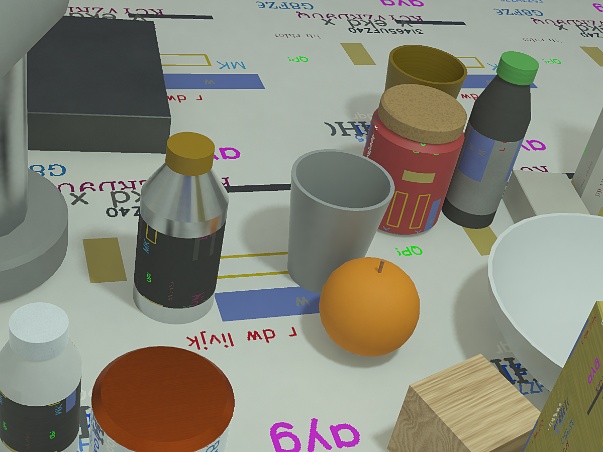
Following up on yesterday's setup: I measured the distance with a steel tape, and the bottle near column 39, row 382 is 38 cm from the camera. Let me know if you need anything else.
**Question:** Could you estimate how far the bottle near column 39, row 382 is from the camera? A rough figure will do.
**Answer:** 38 cm.

